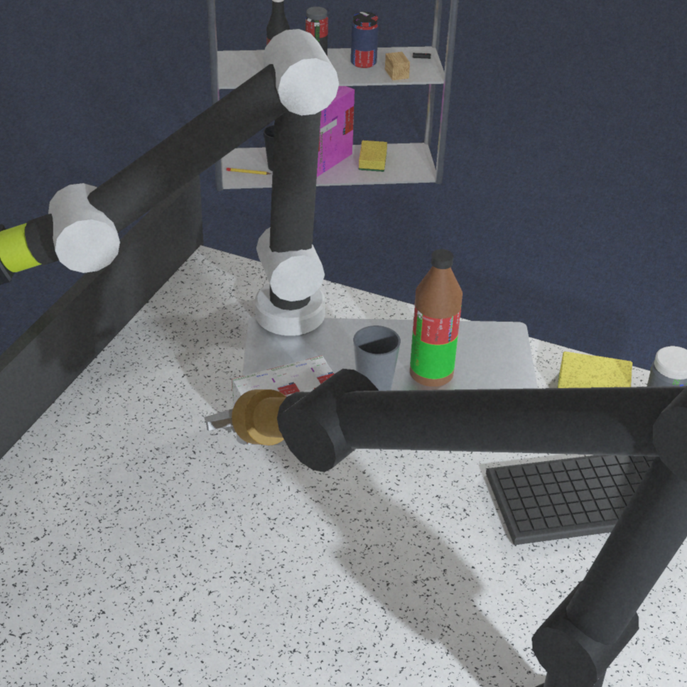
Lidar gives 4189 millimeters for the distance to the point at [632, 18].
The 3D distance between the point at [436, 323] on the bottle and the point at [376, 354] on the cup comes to 100 millimeters.
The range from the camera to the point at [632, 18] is 4189 millimeters.
